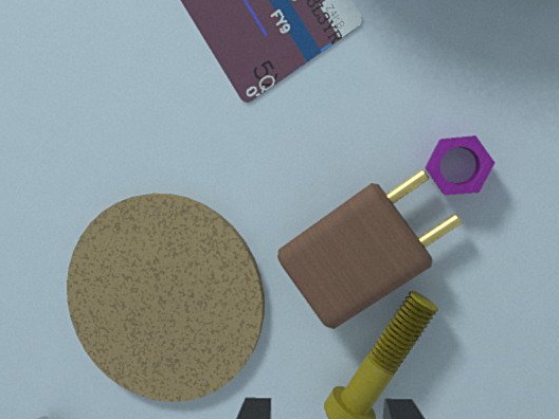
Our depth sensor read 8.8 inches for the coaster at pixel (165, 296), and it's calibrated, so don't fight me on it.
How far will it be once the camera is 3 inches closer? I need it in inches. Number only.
5.8

